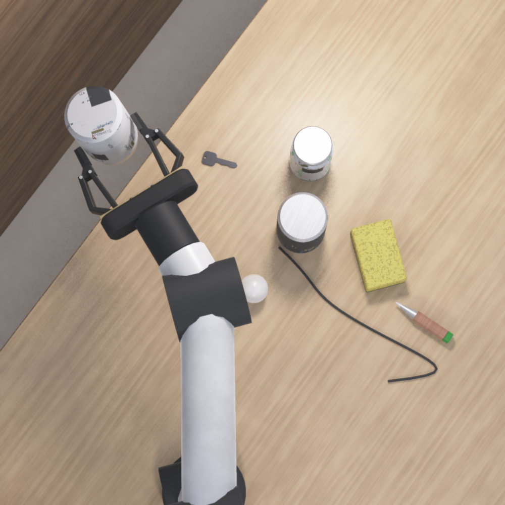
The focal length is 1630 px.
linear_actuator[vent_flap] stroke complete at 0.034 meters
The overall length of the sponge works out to 0.1 meters.
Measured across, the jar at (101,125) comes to 0.08 meters.
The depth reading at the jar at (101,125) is 2.22 meters.
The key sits 2.49 meters from the camera.
